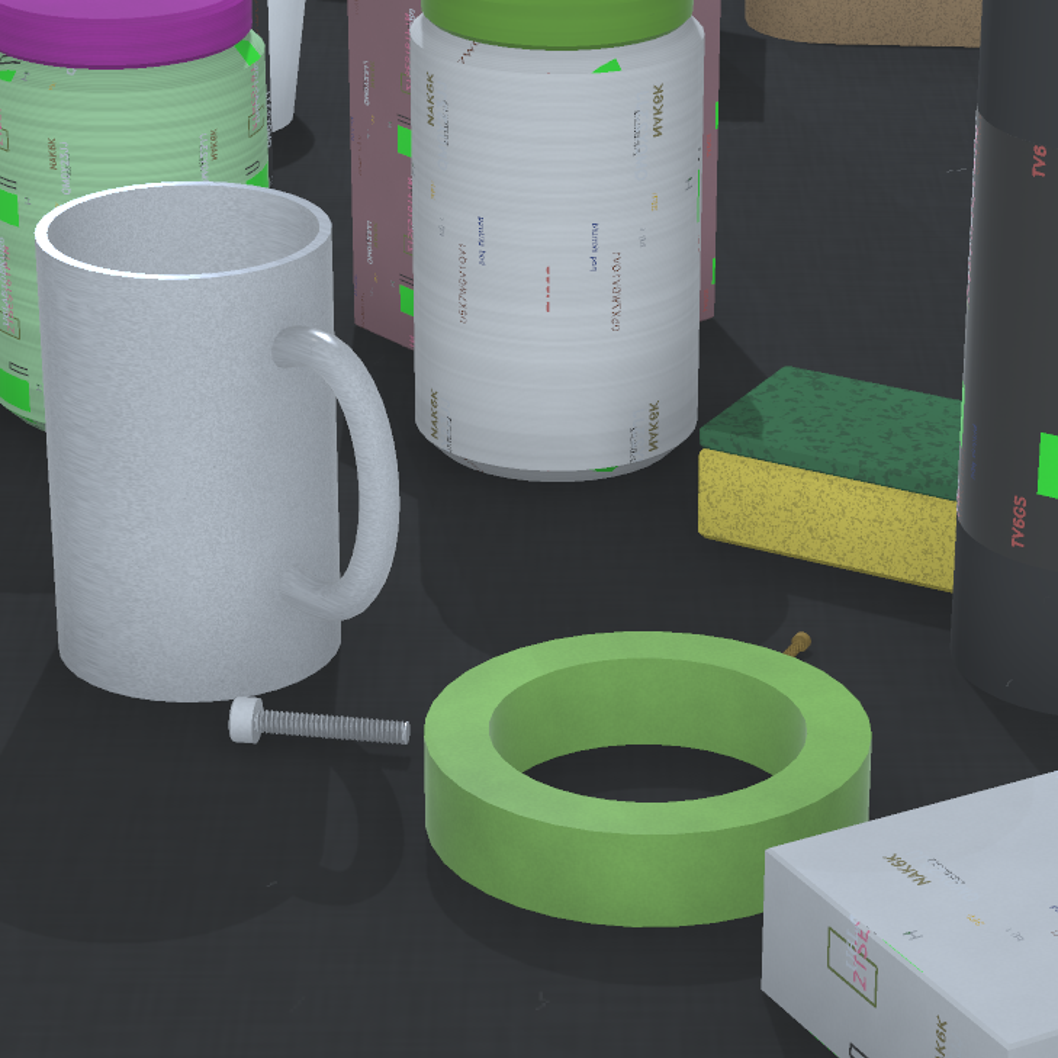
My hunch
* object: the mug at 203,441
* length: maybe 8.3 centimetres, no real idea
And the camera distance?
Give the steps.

Real size: about 13.4 cm
Edges: (206, 182), (236, 697)
Size in pixels = sqrt((236 - 206)^2 + (697 - 182)^2) = 516 px
Focal length: about 3770 px
Depth = focal length * real size / size in pixels = 3770 * 13.4 / 516 = 97.9 cm
